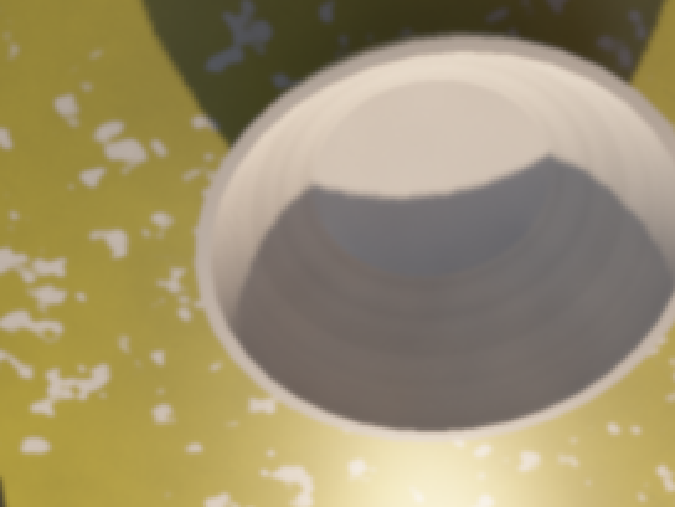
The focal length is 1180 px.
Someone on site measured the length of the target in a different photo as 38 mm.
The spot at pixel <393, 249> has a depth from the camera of 265 mm.
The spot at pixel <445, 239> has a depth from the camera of 264 mm.
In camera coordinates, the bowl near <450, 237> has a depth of 263 mm.
